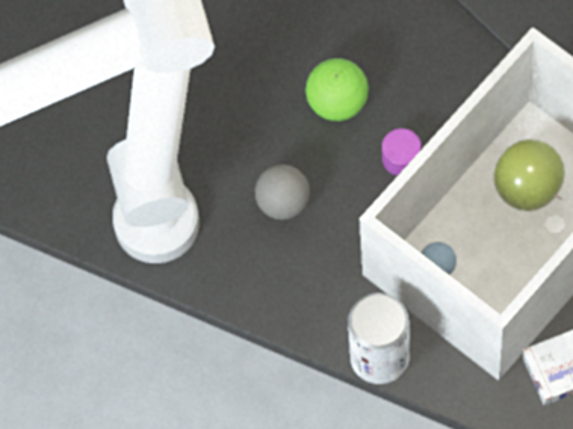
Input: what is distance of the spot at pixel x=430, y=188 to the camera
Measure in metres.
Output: 3.51 m.
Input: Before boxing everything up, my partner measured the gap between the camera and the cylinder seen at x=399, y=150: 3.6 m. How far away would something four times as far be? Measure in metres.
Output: 14.4 m.
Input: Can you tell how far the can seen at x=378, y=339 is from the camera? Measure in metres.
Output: 3.42 m.
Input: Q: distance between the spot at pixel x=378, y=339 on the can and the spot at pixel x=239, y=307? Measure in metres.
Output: 0.22 m.
